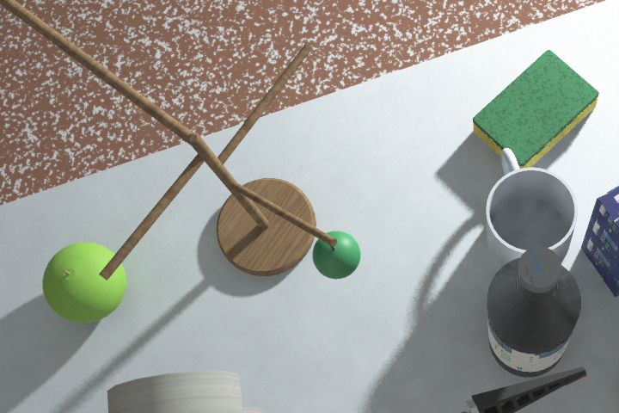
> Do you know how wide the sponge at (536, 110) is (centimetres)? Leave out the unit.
8
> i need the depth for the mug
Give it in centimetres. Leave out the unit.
98
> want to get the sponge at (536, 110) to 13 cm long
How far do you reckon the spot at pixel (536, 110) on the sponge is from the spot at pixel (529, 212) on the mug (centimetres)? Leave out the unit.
11
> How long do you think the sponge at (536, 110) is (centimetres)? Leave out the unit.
12
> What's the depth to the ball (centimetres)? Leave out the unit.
82
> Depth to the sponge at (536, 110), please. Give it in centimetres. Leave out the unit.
98
